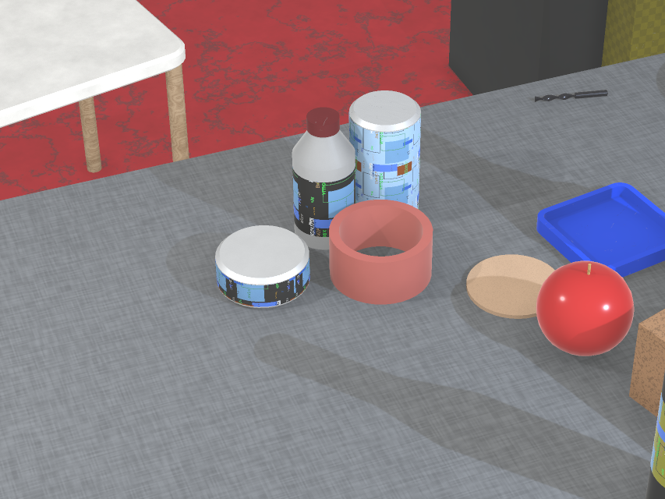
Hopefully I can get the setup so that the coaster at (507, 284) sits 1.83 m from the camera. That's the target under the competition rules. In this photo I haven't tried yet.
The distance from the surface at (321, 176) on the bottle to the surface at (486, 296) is 0.18 m.
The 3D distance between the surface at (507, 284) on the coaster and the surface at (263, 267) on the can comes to 0.22 m.
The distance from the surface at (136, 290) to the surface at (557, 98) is 0.52 m.
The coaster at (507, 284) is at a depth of 1.49 m.
